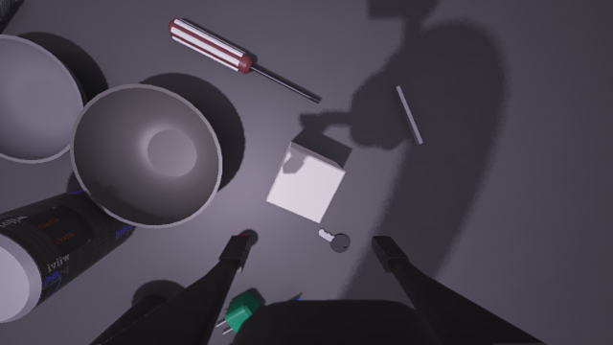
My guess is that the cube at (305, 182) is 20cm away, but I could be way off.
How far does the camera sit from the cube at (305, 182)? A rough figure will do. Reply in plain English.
Roughly 22cm from the viewpoint.
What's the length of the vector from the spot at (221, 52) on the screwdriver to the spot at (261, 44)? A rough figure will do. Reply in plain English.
Around 4cm.
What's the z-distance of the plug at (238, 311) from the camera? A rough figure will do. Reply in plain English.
Roughly 27cm from the viewpoint.
